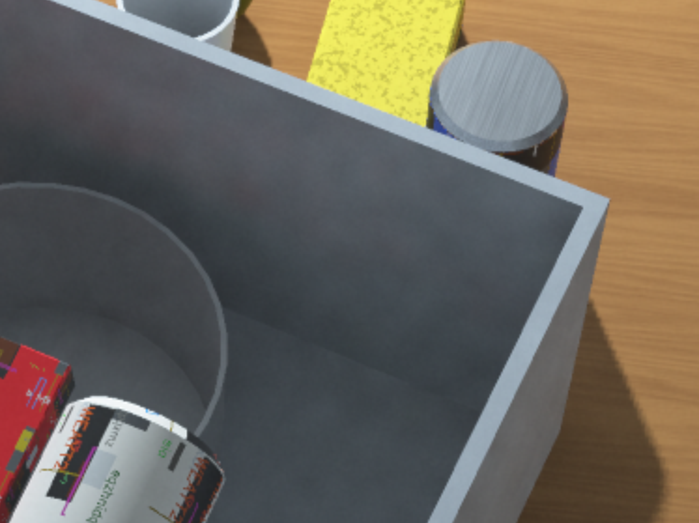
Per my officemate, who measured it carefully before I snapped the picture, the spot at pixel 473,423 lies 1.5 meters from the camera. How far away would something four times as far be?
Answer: 6 meters
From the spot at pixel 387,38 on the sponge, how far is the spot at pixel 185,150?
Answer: 0.21 meters
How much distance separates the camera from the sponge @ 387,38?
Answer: 1.59 meters
